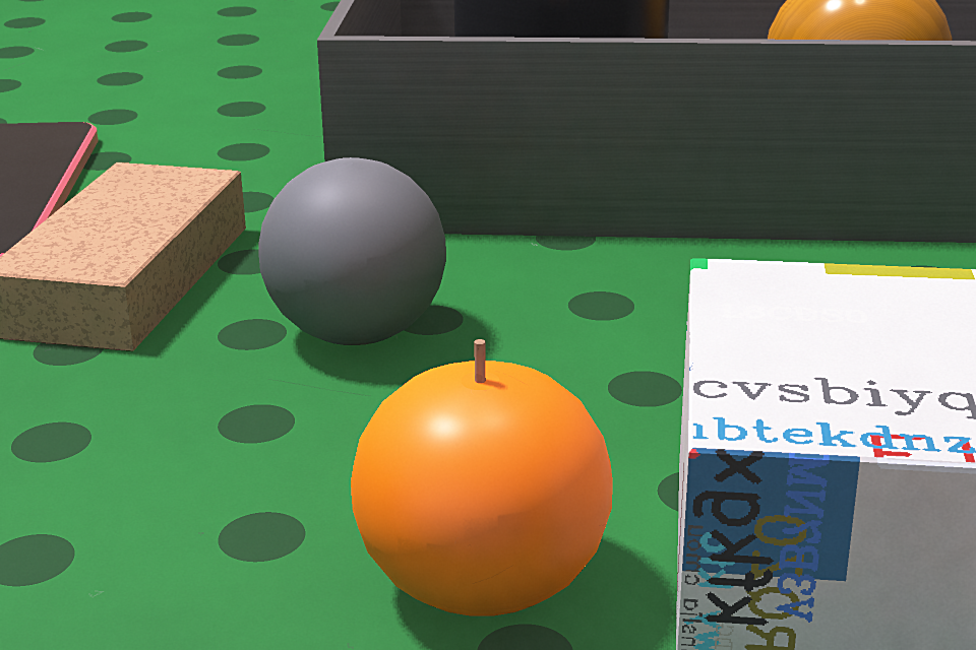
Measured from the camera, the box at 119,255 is 49.6 centimeters away.
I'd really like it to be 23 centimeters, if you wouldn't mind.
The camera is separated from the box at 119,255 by 49.6 centimeters.
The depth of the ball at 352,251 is 45.3 centimeters.
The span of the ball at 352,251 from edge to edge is 5.8 centimeters.
